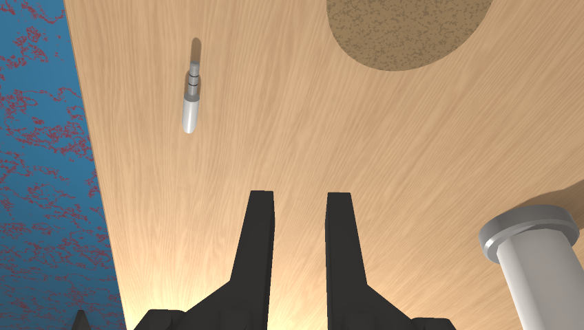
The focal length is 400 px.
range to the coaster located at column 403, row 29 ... 0.248 m
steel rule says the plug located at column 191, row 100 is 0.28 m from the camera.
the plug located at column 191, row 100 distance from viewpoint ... 0.28 m
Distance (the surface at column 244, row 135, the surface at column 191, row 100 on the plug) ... 0.054 m
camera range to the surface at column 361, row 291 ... 0.085 m
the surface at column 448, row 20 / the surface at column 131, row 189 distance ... 0.297 m
